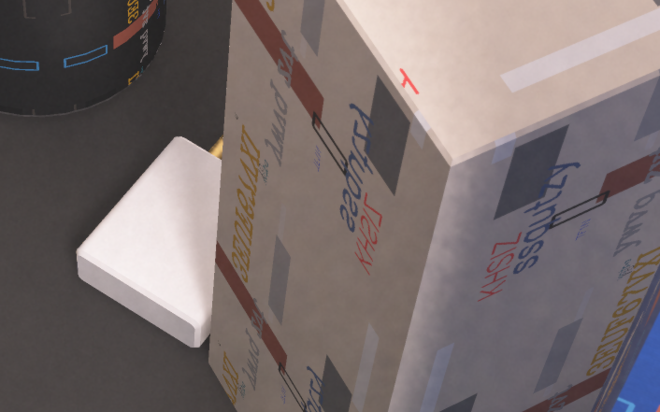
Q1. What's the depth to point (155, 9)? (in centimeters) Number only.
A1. 53.3

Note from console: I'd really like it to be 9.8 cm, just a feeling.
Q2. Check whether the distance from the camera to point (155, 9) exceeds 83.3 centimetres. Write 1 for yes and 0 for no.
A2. 0

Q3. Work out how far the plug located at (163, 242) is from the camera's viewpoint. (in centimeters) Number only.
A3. 50.6

